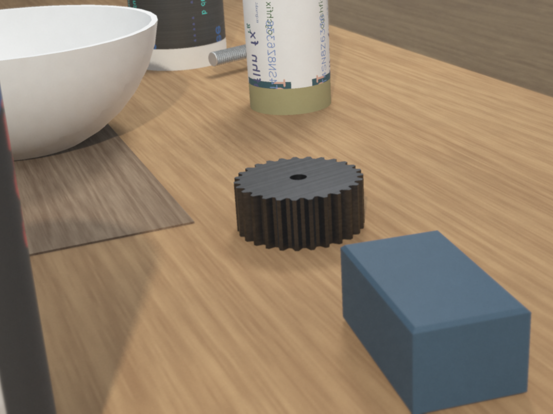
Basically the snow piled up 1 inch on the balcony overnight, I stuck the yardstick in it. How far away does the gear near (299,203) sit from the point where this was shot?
roughly 13 inches
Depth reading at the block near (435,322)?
roughly 9 inches
